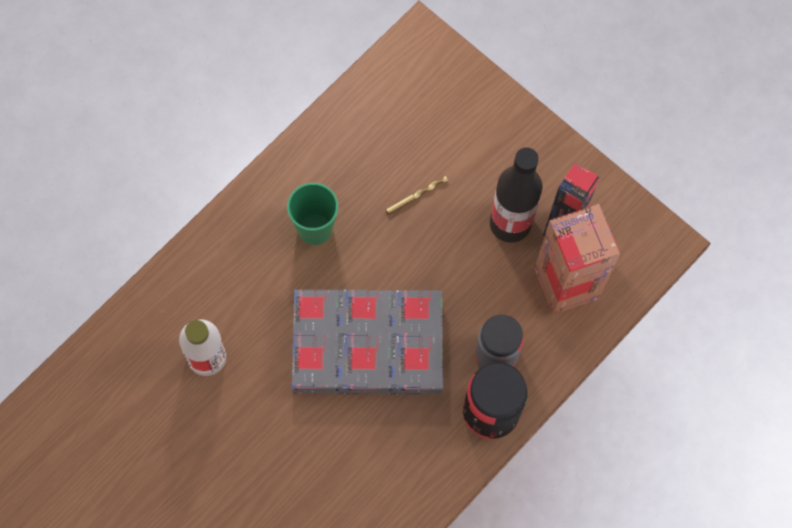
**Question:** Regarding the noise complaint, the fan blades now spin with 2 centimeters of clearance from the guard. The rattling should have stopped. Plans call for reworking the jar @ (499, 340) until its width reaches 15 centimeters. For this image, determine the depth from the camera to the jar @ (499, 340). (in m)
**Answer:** It's roughly 1.96 m from the lens.

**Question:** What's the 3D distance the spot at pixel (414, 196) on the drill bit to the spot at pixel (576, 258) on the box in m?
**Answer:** roughly 0.31 m

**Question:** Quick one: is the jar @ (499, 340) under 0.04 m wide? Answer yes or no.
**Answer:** No.

